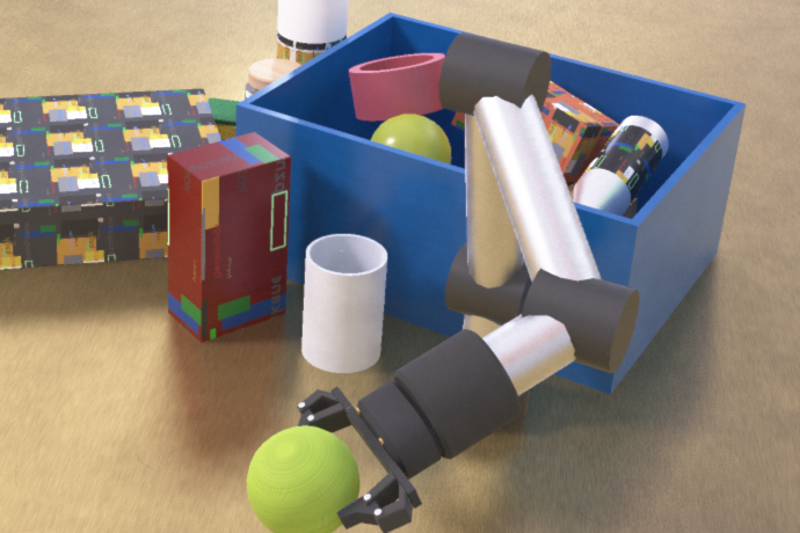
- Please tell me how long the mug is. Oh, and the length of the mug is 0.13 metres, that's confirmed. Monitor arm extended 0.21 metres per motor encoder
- 0.13 metres.
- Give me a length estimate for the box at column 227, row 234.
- About 0.19 metres.
